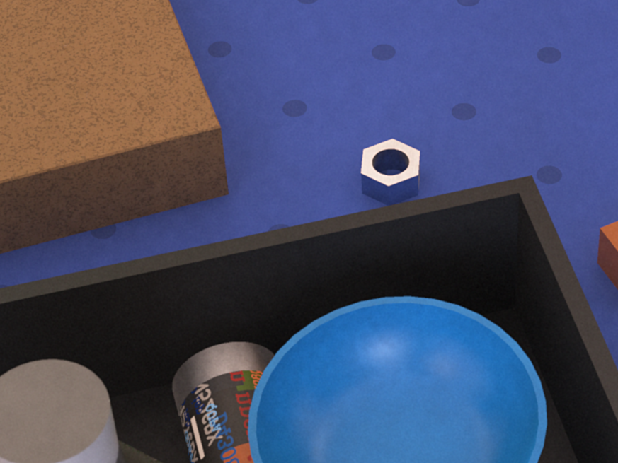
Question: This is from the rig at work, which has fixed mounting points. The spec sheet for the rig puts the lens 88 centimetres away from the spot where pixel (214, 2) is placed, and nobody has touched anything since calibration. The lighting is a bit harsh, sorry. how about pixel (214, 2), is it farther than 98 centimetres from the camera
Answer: no

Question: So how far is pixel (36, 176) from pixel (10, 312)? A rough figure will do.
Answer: 9 centimetres

